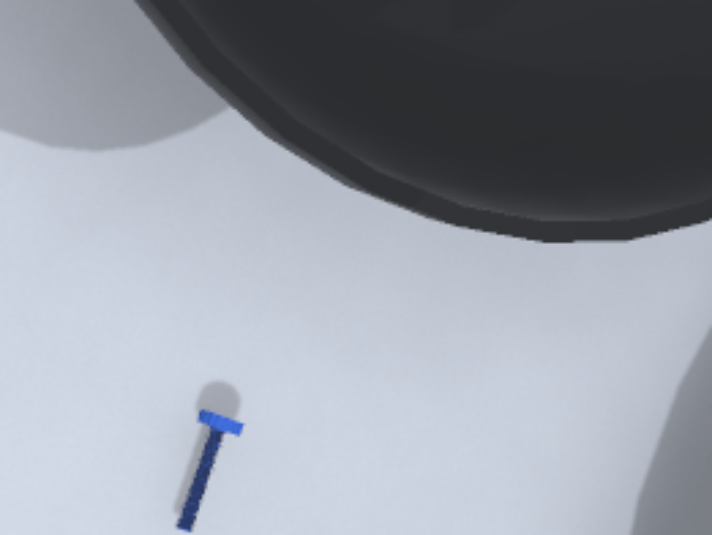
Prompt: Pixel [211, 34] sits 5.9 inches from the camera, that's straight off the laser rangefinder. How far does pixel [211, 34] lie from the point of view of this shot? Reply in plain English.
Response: The range from the camera to pixel [211, 34] is 5.9 inches.

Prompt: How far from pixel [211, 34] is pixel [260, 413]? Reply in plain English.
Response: Measured in 3D, the distance from pixel [260, 413] to pixel [211, 34] is 2.1 inches.

